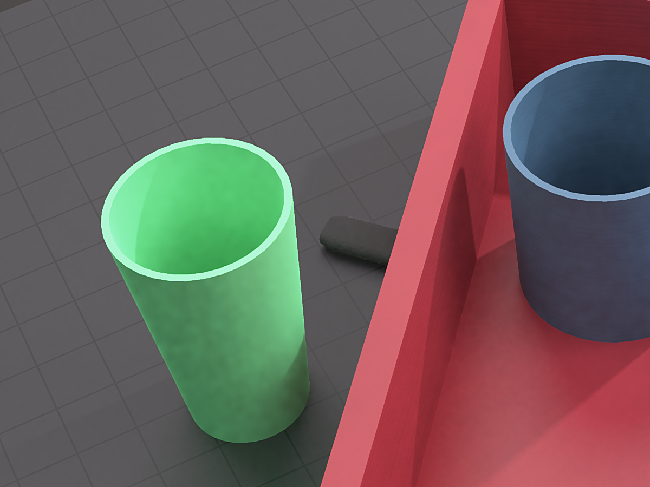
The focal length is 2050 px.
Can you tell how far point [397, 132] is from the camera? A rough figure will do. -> 93cm
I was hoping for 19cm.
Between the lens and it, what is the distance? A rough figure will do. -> 93cm
